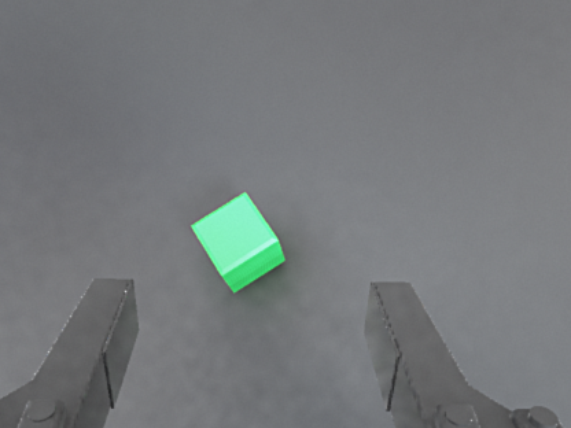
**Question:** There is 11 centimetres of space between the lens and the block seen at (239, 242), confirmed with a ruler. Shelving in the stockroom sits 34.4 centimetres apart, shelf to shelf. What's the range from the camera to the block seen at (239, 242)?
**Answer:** 11 centimetres

